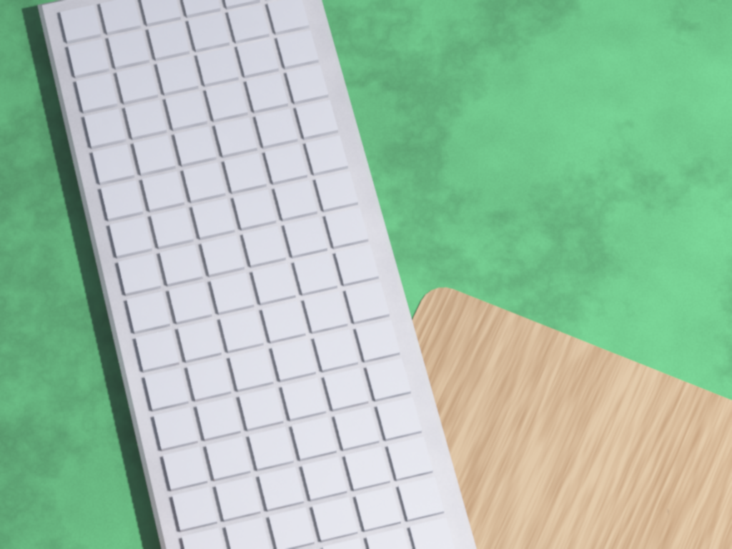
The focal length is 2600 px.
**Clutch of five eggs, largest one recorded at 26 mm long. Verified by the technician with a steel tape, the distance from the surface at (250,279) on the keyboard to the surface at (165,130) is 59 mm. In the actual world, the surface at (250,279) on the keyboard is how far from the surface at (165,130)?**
You said it's 59 mm.

